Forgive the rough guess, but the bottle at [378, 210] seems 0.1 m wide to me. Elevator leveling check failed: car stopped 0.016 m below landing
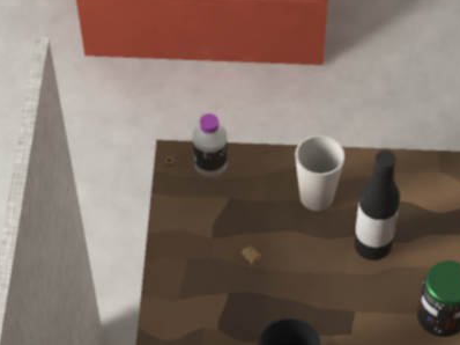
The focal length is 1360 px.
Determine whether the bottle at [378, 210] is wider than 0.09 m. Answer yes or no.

no

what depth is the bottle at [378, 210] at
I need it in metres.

2.02 m

